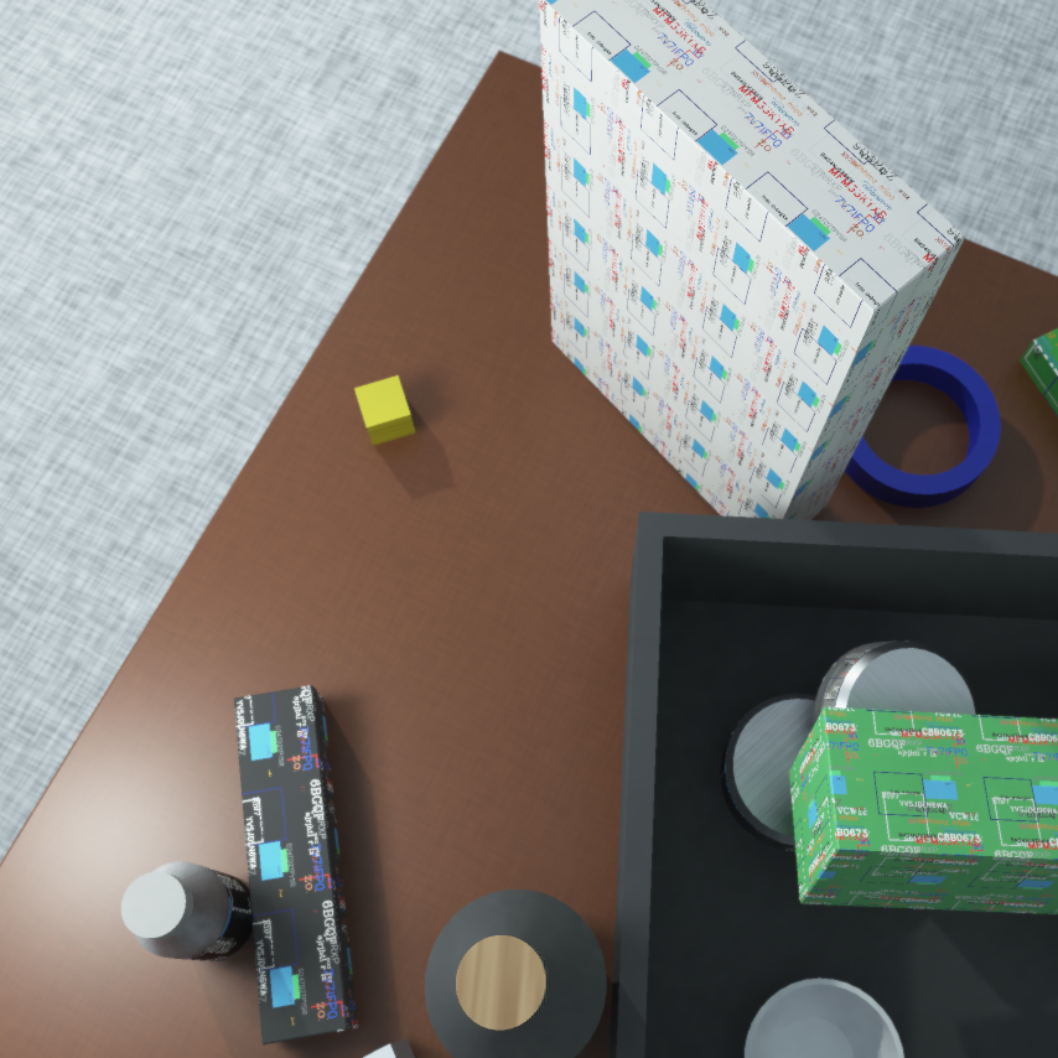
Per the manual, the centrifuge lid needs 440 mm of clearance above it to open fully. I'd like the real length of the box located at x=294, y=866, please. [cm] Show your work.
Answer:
Distance: about 70.7 cm
Edge pixels: (274, 692), (310, 1035)
Size in the image = sqrt((310 - 274)^2 + (1035 - 692)^2) = 345 px
Focal length: about 1310 px
True size = distance * size in the image / focal length = 70.7 * 345 / 1310 = 18.6 cm
